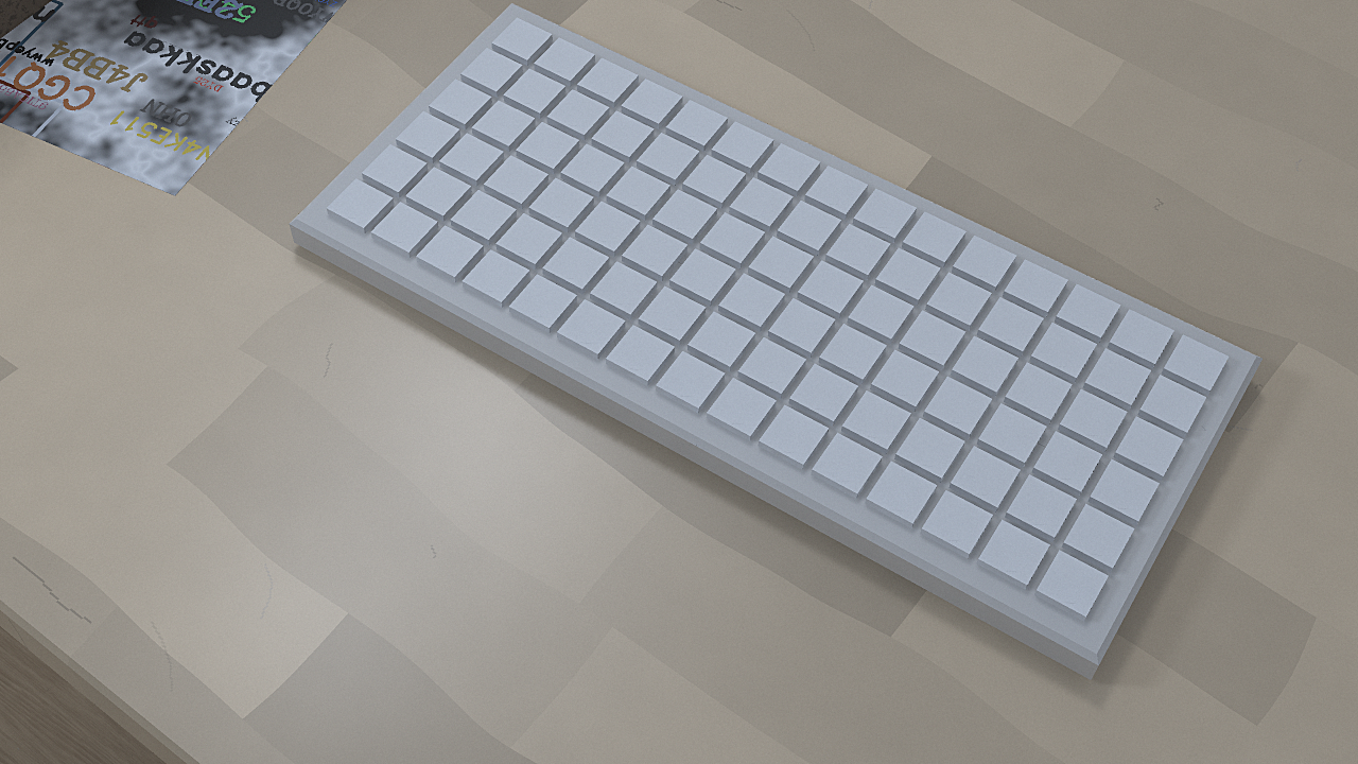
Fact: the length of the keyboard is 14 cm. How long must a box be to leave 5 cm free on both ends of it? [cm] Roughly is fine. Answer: 24
